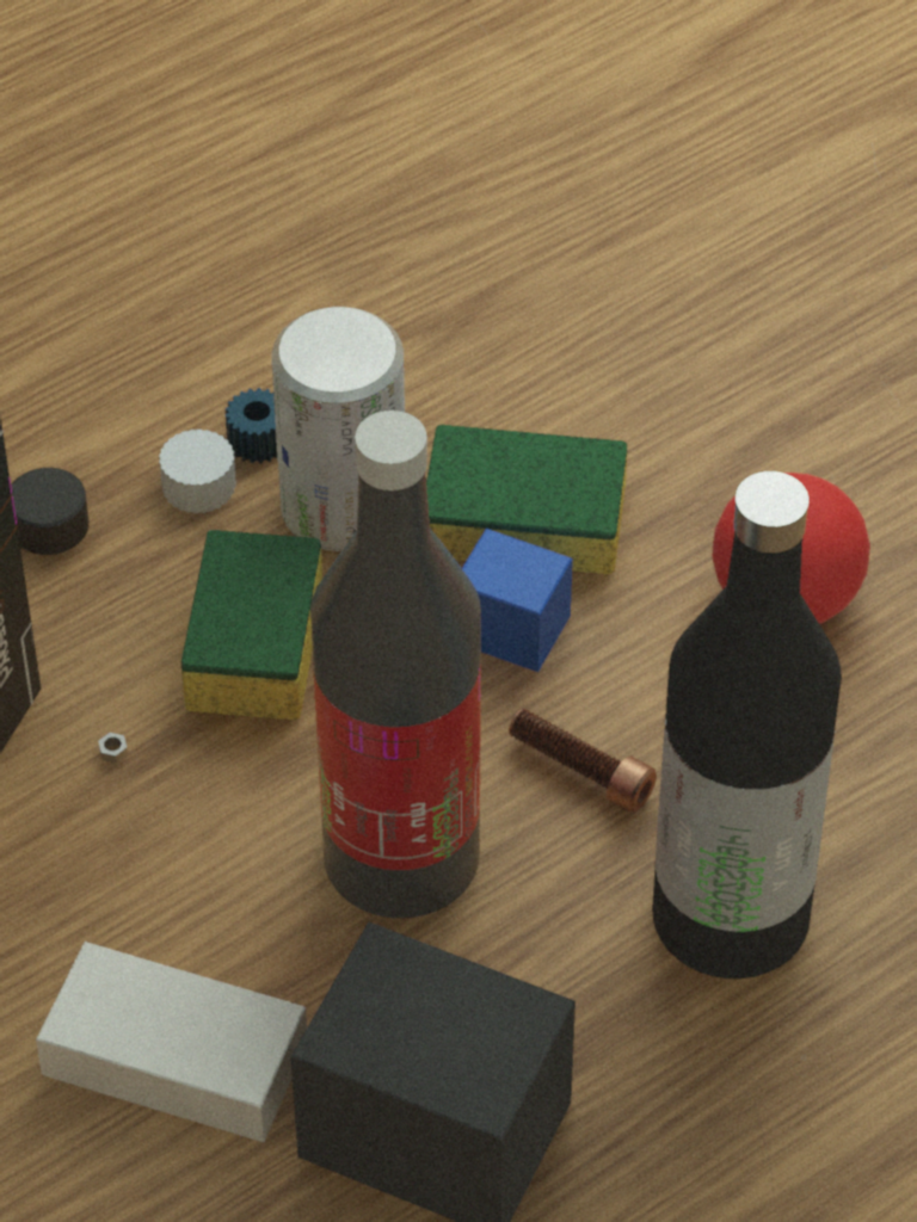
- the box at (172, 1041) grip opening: 0.06 m
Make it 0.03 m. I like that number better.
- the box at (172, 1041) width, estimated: 0.06 m
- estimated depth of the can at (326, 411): 1.77 m
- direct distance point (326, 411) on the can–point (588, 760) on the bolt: 0.22 m
